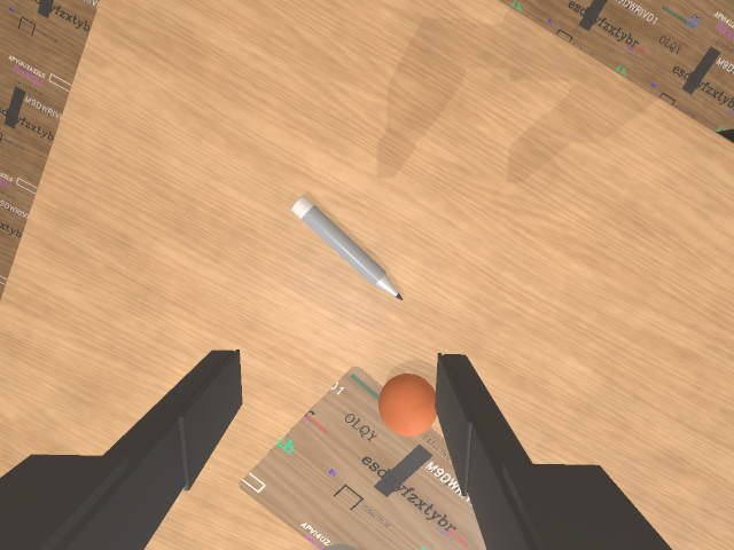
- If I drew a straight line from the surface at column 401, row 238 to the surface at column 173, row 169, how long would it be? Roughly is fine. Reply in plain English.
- roughly 22 centimetres
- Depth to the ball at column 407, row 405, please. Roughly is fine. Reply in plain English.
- Estimated at 33 centimetres.
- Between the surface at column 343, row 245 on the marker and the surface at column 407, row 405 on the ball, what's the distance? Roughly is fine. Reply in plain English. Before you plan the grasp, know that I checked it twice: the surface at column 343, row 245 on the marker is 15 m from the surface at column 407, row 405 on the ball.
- It looks closer to 15 centimetres, so I'd double-check that 15 m.
